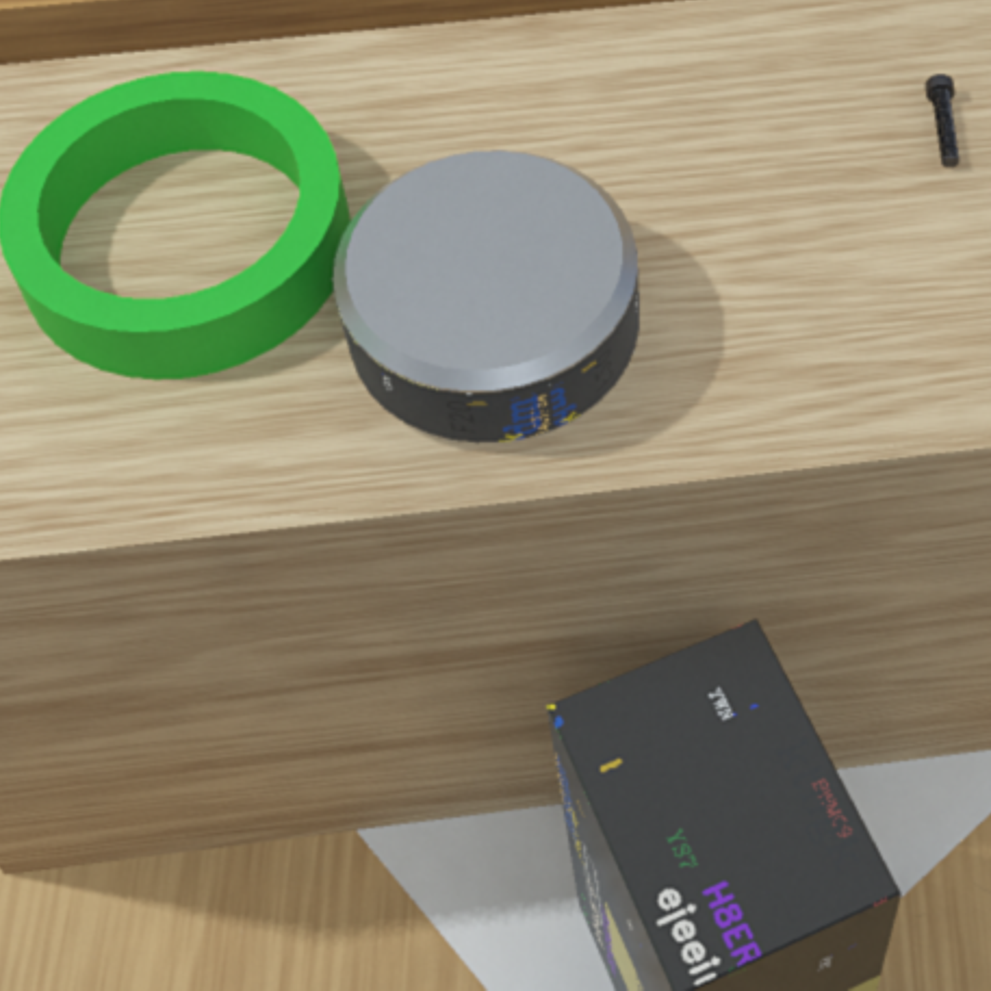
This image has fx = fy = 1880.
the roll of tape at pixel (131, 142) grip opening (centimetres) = 9.6
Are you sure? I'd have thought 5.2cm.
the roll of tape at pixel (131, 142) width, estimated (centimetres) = 9.6
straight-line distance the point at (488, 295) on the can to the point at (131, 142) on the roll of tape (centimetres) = 14.3
